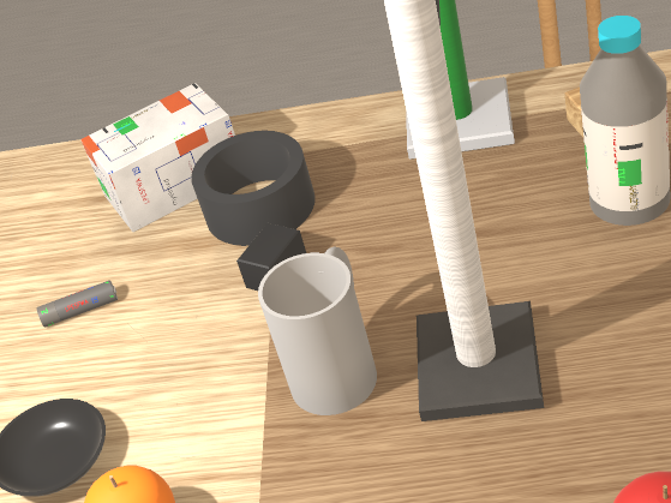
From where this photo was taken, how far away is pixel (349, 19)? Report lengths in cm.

~276.9 centimeters

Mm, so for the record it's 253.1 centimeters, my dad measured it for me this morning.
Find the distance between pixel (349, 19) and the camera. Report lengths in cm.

253.1 centimeters

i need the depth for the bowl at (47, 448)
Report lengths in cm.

~83.7 centimeters

